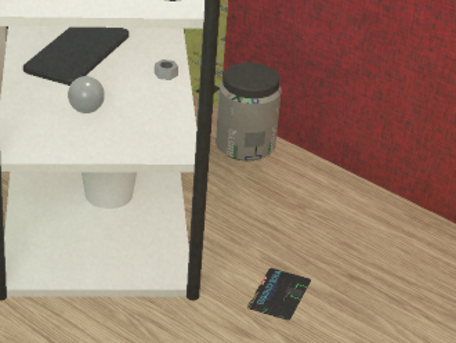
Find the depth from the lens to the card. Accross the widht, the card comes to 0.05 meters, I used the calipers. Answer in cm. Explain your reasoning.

Actual size ≈ 5.0 cm (your figure)
Edges: (259, 284), (298, 303)
Size in the image = √((298 − 259)² + (303 − 284)²) = 43 px
Focal length ≈ 1260 px
Depth = focal length × actual size / size in the image = 1260 × 5.0 / 43 = 146.5 cm
